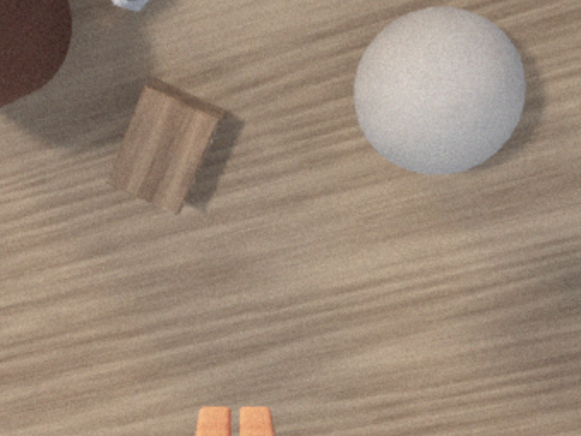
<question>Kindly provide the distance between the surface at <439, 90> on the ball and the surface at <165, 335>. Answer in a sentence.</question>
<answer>The distance from the surface at <439, 90> on the ball to the surface at <165, 335> is 0.195 m.</answer>
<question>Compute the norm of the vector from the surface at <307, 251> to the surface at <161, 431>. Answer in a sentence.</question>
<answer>The straight-line distance between the surface at <307, 251> and the surface at <161, 431> is 0.132 m.</answer>
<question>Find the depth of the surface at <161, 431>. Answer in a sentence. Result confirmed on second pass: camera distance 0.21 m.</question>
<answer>The depth of the surface at <161, 431> is 0.21 m.</answer>
